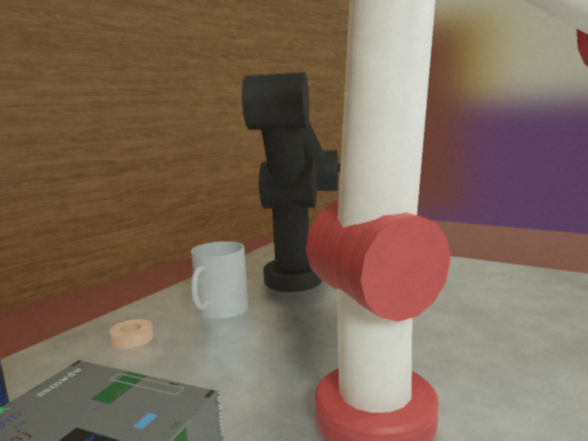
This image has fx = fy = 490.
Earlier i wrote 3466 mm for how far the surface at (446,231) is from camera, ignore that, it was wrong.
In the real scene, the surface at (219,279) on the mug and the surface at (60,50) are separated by 3056 mm, point to point.
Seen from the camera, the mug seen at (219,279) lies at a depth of 815 mm.
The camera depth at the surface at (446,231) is 4630 mm.
